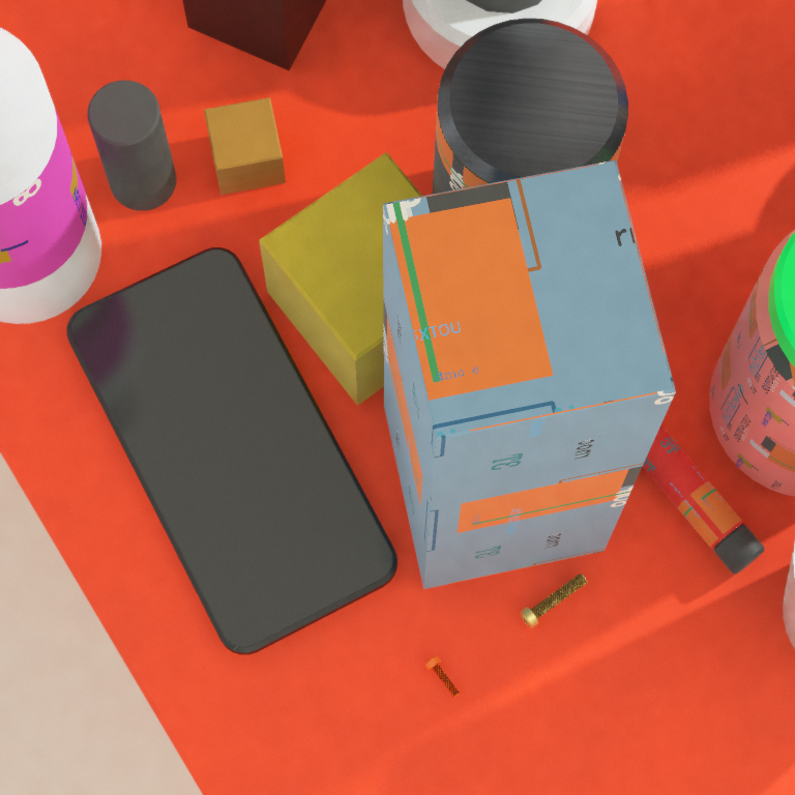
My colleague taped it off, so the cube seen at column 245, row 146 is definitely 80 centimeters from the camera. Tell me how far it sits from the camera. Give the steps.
Distance ≈ 80.0 cm (given)
No estimate is needed, so the answer is 80.0 cm.
